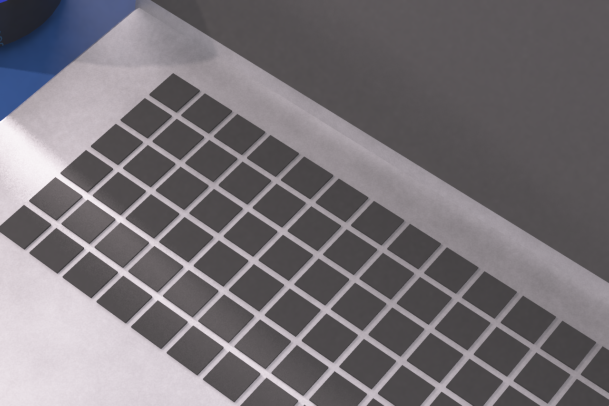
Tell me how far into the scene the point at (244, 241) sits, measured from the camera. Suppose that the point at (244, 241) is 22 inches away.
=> 22 inches
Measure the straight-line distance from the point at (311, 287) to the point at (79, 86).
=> 5.3 inches
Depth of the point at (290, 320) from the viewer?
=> 21.2 inches
